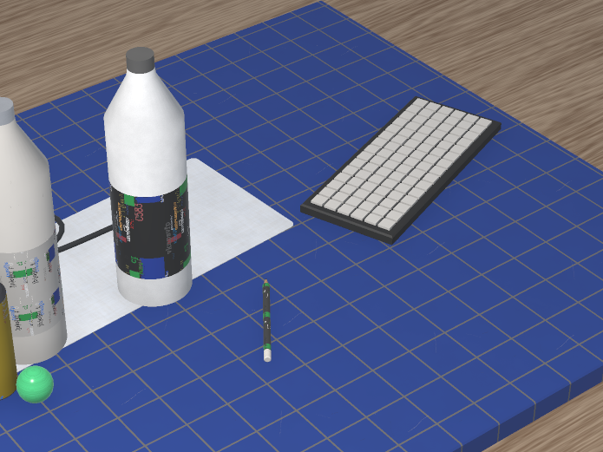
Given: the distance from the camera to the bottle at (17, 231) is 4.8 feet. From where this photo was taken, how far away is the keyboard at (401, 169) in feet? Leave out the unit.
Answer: 5.9
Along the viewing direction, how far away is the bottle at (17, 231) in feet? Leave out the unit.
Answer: 4.8
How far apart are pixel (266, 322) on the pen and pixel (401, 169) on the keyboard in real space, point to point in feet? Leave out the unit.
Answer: 1
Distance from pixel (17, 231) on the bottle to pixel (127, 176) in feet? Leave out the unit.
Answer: 0.4
